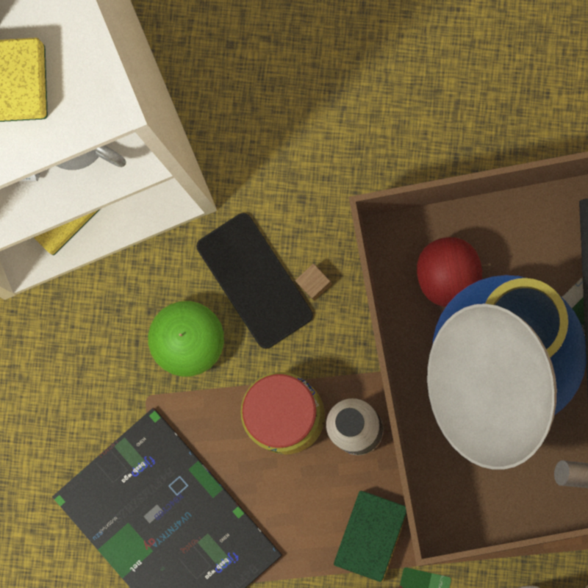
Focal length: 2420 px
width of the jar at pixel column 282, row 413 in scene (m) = 0.09
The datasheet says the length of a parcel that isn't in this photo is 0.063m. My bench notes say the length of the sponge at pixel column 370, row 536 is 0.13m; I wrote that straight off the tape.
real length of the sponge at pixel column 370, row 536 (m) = 0.13
